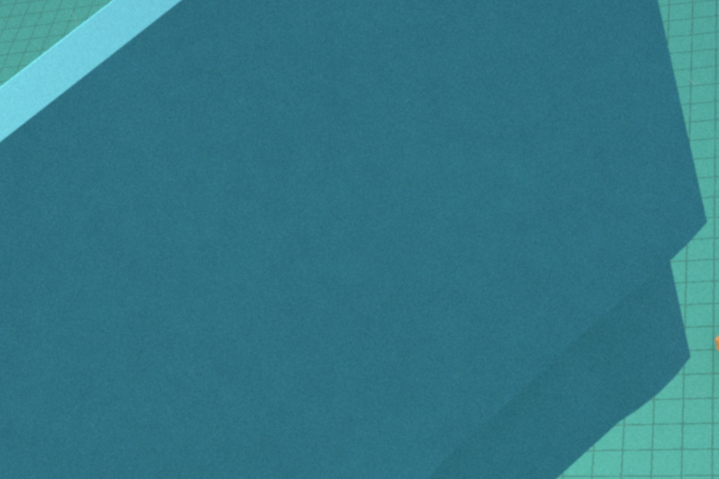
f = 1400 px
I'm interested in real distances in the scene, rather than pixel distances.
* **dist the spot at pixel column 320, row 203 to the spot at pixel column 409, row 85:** 2.9 centimeters.
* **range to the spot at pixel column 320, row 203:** 26.8 centimeters.
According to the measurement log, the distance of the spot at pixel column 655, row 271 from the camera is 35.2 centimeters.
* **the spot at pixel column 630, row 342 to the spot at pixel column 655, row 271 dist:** 5.1 centimeters.
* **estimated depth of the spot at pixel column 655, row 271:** 35.2 centimeters.
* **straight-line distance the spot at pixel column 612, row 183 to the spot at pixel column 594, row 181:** 0.7 centimeters.
